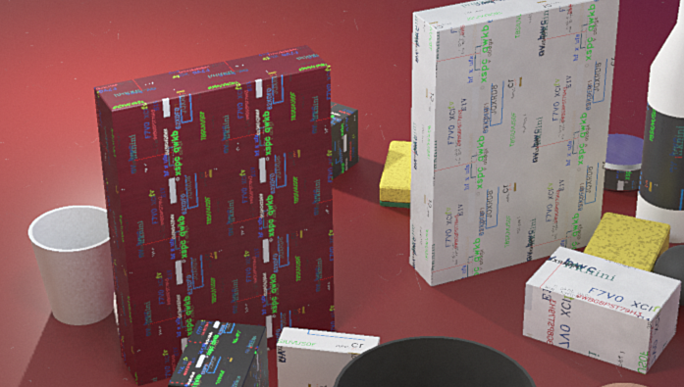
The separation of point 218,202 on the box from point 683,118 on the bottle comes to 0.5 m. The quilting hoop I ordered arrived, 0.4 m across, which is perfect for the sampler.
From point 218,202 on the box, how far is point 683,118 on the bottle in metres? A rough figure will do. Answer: 0.5
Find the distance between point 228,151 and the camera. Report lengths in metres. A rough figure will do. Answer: 1.3
